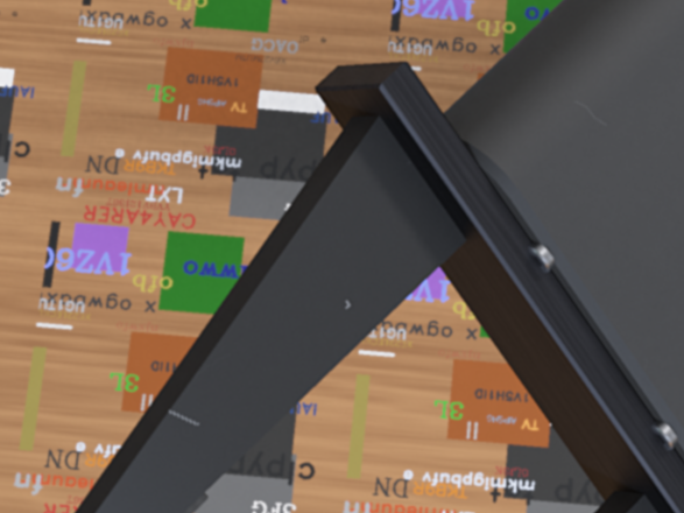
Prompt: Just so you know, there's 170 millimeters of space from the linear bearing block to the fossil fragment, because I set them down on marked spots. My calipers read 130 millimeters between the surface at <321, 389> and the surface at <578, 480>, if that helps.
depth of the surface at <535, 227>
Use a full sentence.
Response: The surface at <535, 227> has a depth from the camera of 475 millimeters.

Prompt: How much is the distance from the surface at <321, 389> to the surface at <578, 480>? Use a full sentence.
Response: The segment joining the surface at <321, 389> and the surface at <578, 480> has a length of 130 millimeters.

